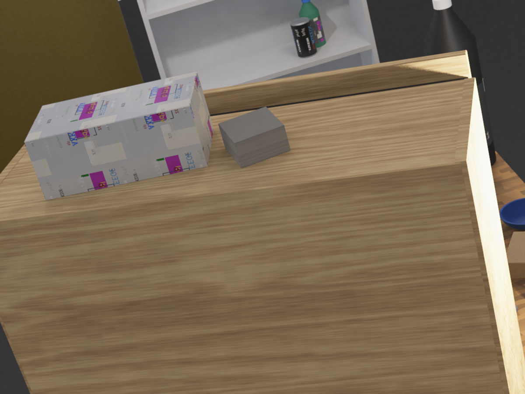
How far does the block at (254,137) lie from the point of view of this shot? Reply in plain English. The z-distance from the camera to the block at (254,137) is 111.2 centimeters.
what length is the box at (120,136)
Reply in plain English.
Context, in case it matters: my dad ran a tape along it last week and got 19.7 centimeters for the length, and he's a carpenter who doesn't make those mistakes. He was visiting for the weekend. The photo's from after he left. The span of the box at (120,136) along its longest direction is 19.7 centimeters.
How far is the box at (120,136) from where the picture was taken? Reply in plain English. The box at (120,136) sits 118.9 centimeters from the camera.
